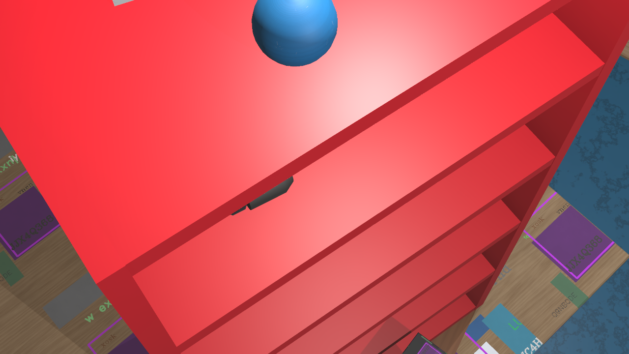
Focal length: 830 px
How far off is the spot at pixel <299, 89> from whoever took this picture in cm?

39.1 centimetres.

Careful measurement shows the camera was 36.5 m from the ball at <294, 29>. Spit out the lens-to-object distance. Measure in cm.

That 36.5 m doesn't fit this picture. I'd estimate 36.5 centimetres.

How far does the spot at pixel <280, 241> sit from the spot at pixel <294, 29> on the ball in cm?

17.2 centimetres.

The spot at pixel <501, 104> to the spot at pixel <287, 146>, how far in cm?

21.5 centimetres.

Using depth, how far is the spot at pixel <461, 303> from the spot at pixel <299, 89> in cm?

70.4 centimetres.

